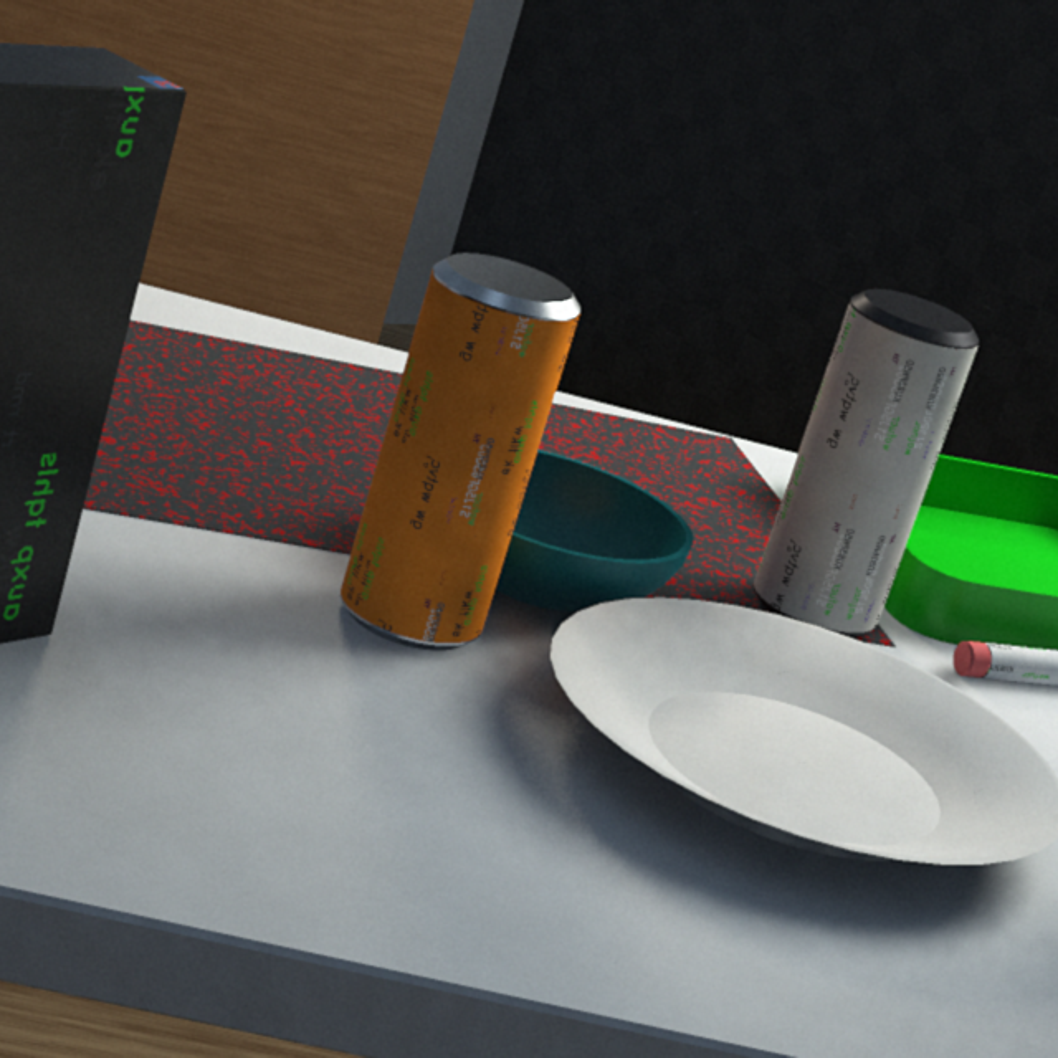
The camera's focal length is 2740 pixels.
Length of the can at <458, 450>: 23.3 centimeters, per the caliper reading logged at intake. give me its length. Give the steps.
True size ≈ 23.3 cm, as given
No estimate is needed, so the answer is 23.3 cm.
